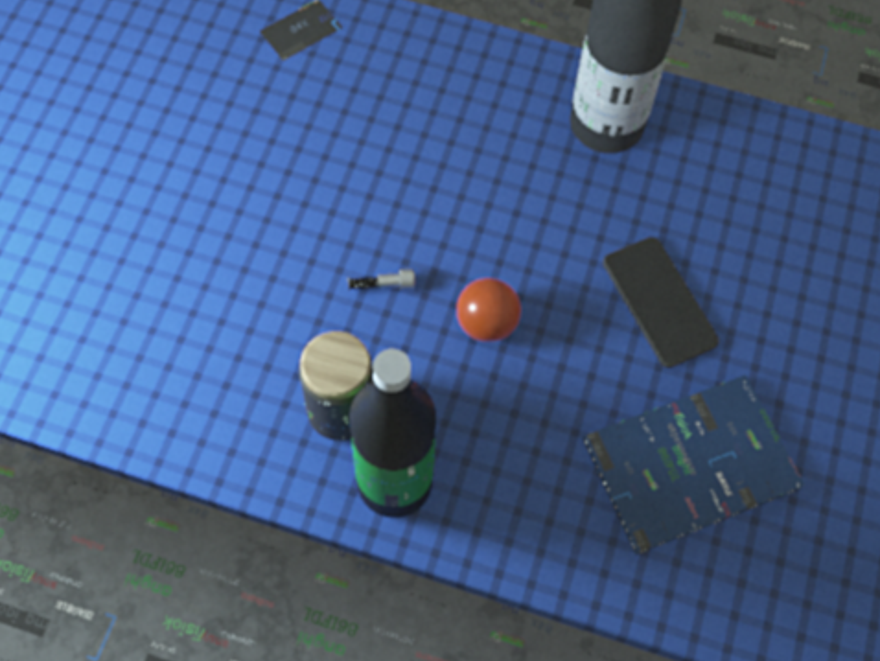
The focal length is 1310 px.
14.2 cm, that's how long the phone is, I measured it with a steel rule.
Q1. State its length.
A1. 14.2 cm.

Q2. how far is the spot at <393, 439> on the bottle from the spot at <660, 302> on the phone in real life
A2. ~41.1 cm.

